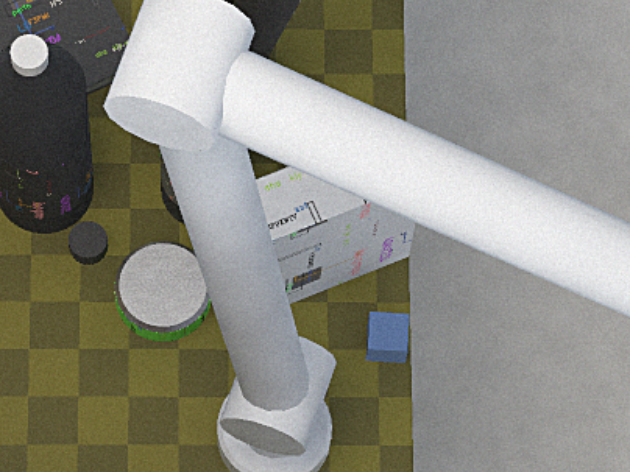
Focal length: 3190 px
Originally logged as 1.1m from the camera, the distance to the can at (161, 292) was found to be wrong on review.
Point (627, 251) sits 2.1m from the camera.
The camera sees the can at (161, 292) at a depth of 2.8m.
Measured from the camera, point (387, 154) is 2.1m away.
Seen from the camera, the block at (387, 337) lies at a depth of 2.8m.
